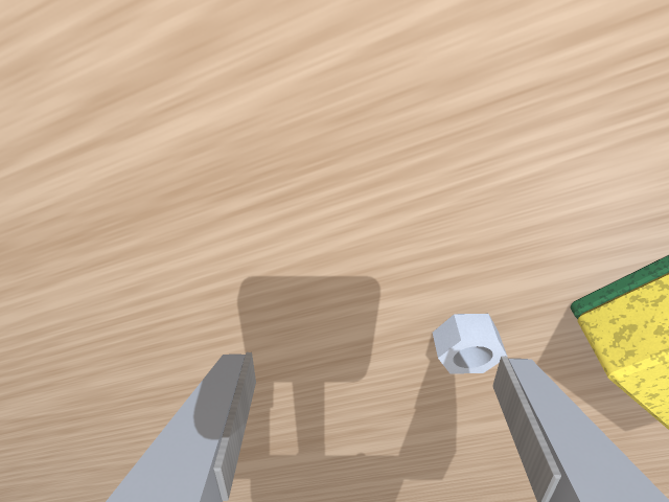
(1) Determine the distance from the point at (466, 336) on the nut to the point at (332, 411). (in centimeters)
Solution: about 10 centimeters
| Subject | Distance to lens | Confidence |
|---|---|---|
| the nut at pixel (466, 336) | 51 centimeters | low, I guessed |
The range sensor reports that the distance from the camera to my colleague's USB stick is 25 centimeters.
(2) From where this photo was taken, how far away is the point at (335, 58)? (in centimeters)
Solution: about 11 centimeters
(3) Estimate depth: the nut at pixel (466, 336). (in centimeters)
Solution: about 17 centimeters
